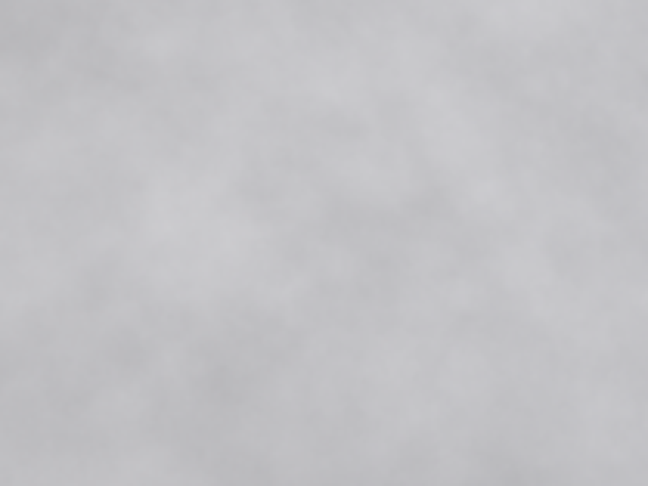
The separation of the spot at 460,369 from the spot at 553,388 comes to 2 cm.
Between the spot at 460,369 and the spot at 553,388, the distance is 2 cm.
